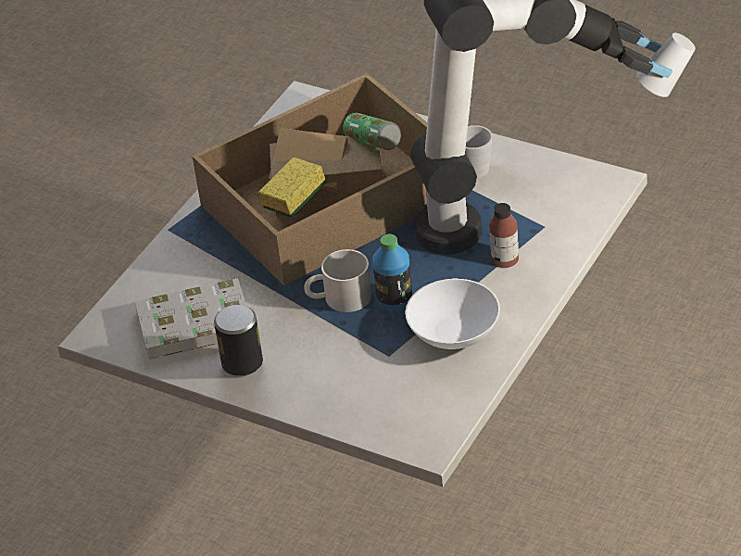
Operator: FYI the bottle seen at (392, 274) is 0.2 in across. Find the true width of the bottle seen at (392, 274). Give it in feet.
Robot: It looks closer to 0.2 feet, so I'd double-check that 0.2 in.
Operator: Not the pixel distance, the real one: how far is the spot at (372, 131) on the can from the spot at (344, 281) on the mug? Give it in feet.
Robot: 1.1 feet
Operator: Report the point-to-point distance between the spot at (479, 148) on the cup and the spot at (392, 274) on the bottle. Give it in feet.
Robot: 1.3 feet
